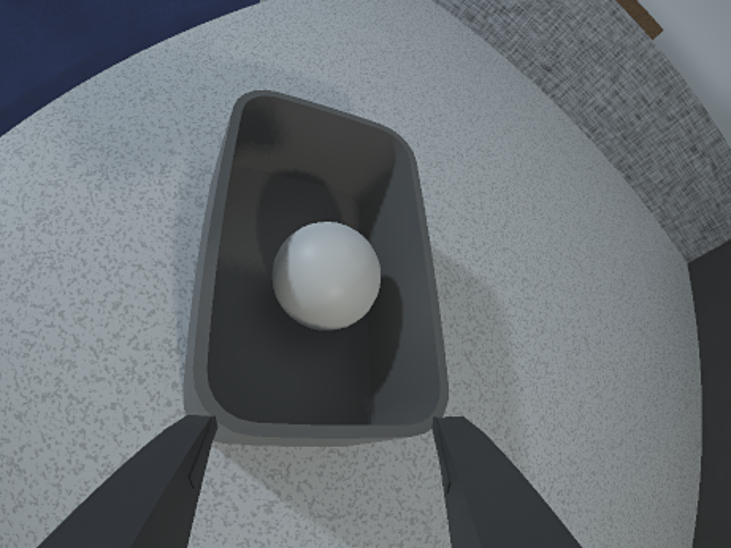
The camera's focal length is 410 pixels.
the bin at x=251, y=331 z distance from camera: 25 cm
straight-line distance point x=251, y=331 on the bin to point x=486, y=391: 20 cm
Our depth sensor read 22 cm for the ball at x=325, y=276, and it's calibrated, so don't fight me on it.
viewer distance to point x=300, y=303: 23 cm
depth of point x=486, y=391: 32 cm
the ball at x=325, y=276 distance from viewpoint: 22 cm
